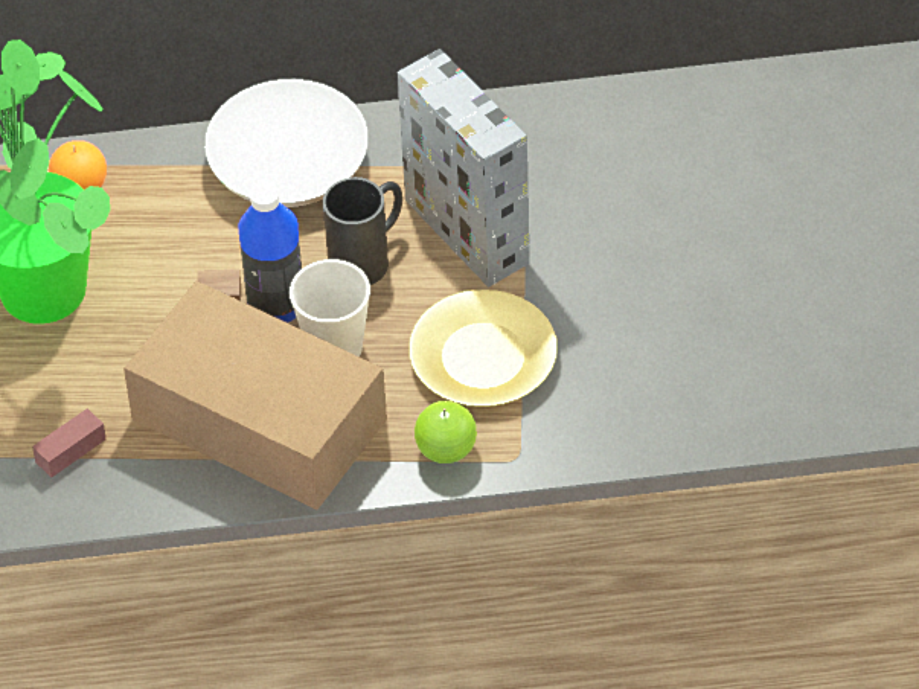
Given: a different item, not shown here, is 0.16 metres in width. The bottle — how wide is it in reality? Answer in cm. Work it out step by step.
Depth ≈ 400.4 cm
Edges: (241, 255), (298, 249)
Size in the image = √((298 − 241)² + (255 − 249)²) = 57 px
Focal length ≈ 3790 px
Actual size = depth × size in the image ÷ focal length = 400.4 × 57 ÷ 3790 = 6.0 cm
